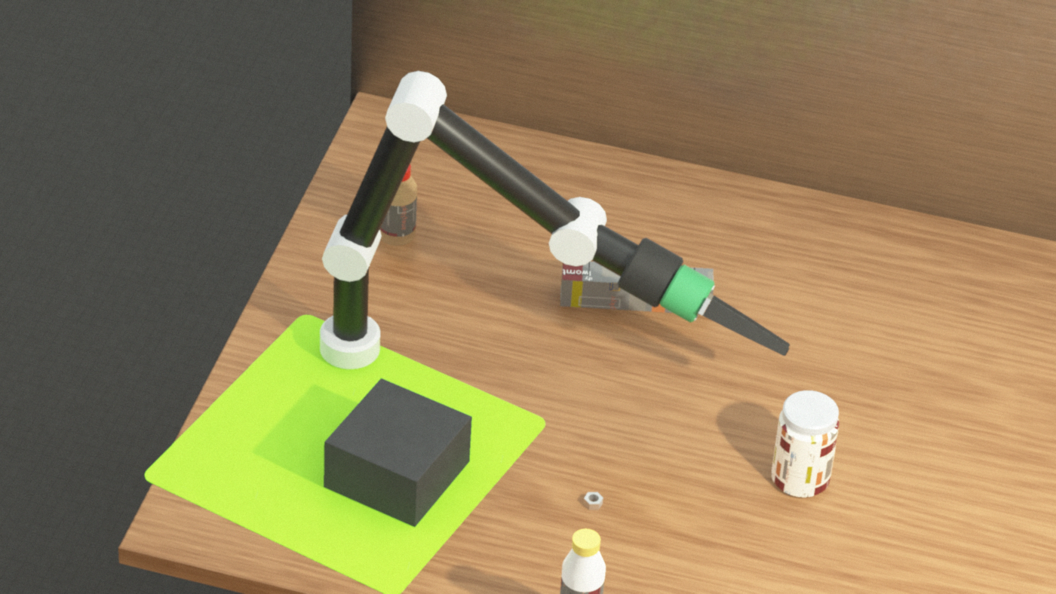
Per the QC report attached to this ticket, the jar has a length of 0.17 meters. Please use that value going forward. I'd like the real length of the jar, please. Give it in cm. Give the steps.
Actual span = 17.0 cm, as given
No estimate is needed, so the answer is 17.0 cm.
